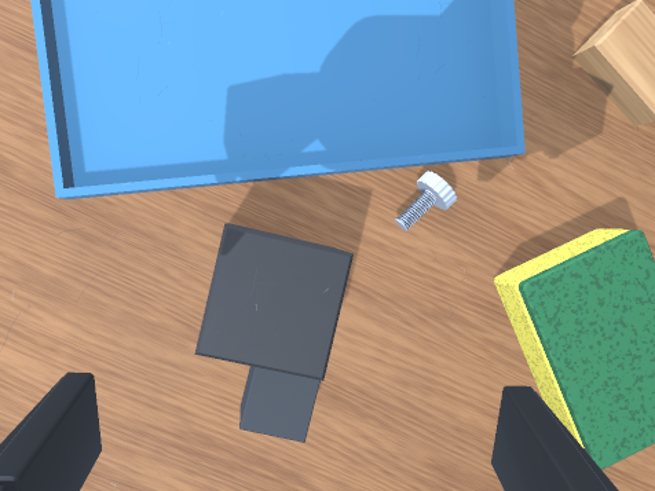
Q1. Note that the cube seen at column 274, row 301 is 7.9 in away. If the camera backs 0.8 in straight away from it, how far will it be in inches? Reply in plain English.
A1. Going by the figure you gave, it's 8.7 in.

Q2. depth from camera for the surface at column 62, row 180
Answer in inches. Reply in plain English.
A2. Depth: 8.6 in.

